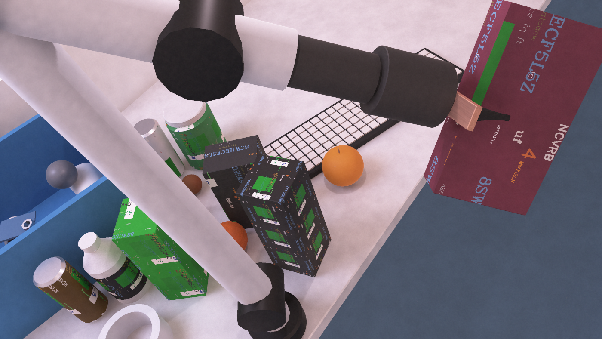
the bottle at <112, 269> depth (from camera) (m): 0.772
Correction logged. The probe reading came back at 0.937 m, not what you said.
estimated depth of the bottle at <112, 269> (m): 0.937
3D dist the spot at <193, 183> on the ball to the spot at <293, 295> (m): 0.395
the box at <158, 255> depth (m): 0.875
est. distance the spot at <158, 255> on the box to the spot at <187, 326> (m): 0.173
